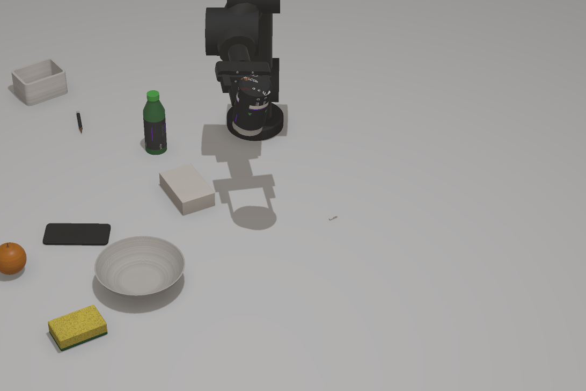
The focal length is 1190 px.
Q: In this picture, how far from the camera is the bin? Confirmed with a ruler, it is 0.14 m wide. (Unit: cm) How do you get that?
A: Physical size = 14.0 cm (your figure)
Edges: (14, 90), (65, 73)
Size in pixels = sqrt((65 - 14)**2 + (90 - 73)**2) = 54 px
Distance = focal length * physical size / size in pixels = 1190 * 14.0 / 54 = 308.5 cm
